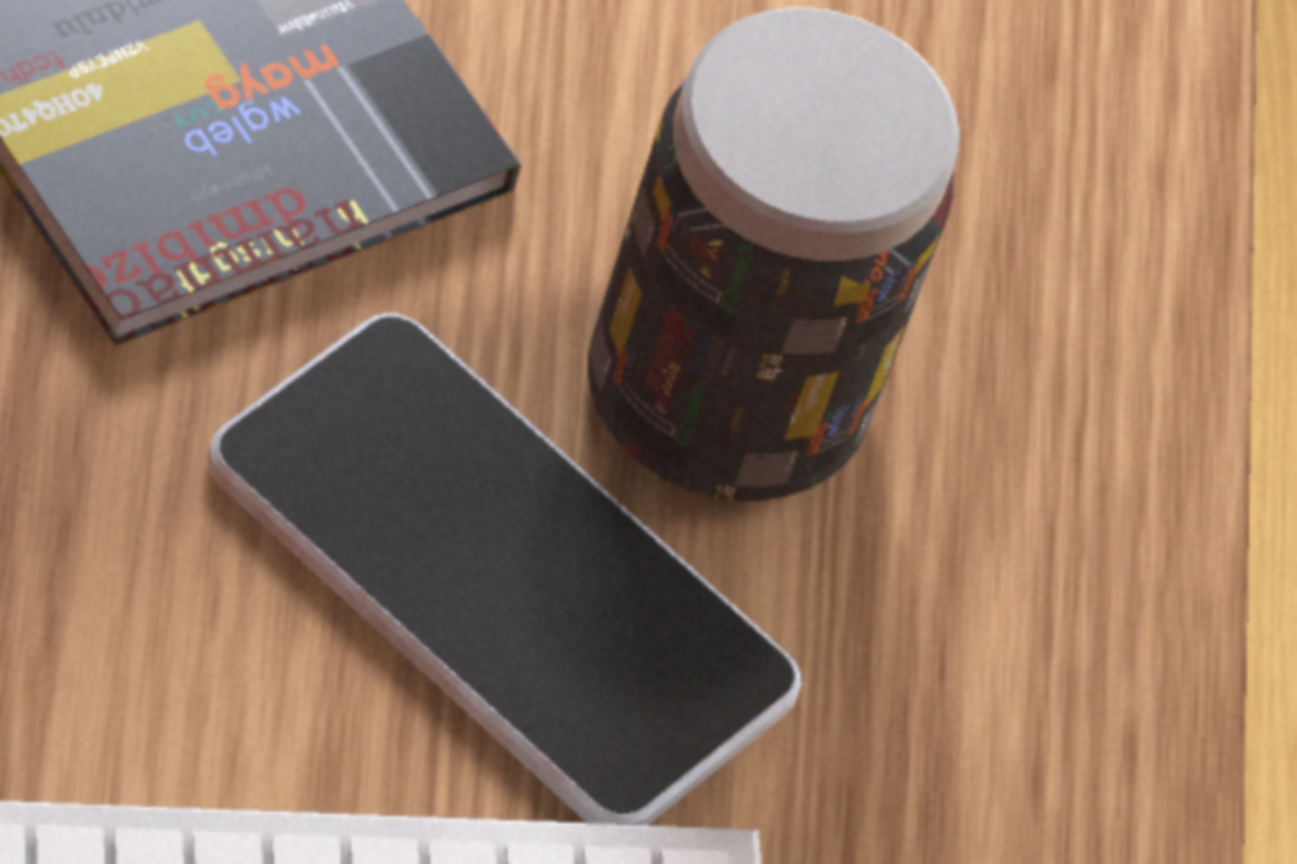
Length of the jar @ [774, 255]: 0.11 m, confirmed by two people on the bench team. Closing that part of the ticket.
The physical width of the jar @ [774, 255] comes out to 0.06 m.
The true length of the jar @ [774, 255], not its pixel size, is 0.11 m.
